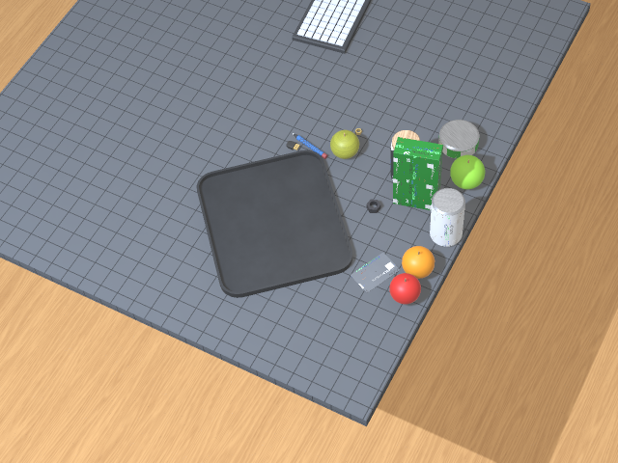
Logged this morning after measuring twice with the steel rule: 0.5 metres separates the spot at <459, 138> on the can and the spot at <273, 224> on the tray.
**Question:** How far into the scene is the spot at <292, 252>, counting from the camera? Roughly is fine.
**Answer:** About 2.8 metres.

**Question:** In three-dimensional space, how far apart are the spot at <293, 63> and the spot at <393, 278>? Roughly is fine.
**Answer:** About 0.7 metres.

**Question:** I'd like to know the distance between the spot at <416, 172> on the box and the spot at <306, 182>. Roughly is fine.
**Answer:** About 0.3 metres.

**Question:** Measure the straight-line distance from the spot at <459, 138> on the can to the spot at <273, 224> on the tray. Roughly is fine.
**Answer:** 0.5 metres.

